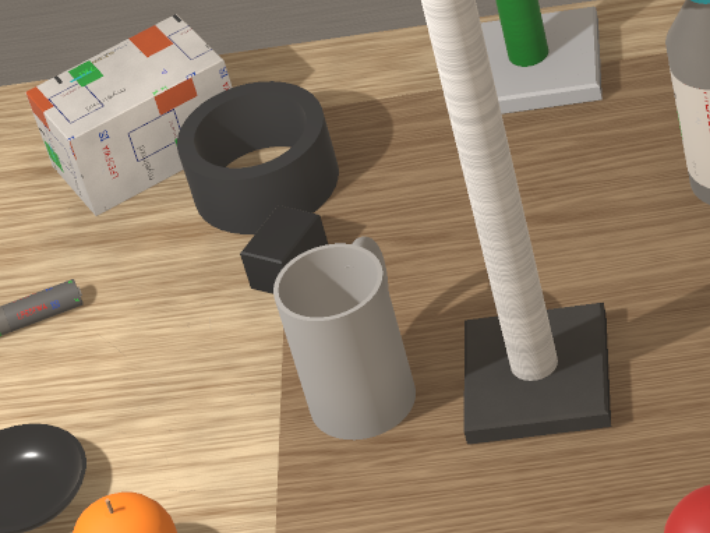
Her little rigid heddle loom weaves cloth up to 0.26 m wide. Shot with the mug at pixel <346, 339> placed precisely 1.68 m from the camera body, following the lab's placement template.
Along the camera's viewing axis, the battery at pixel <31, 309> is 1.87 m out.
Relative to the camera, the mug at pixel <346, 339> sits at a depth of 1.68 m.
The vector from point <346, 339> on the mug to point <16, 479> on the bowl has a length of 0.24 m.
